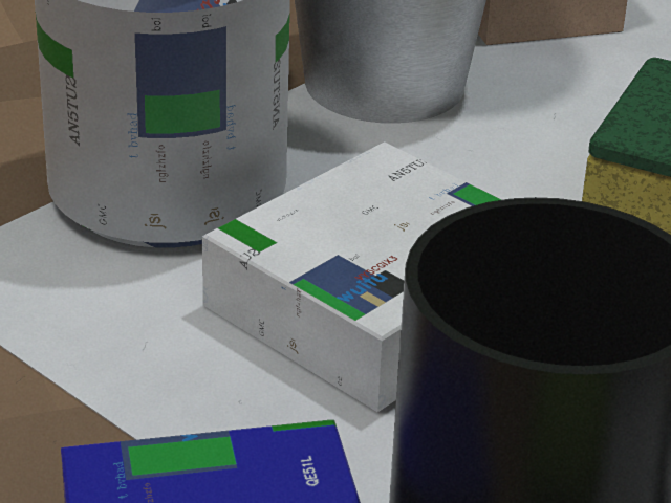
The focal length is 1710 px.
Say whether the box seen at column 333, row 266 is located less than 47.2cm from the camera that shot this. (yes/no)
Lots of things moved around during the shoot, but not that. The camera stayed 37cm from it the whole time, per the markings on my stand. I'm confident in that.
yes
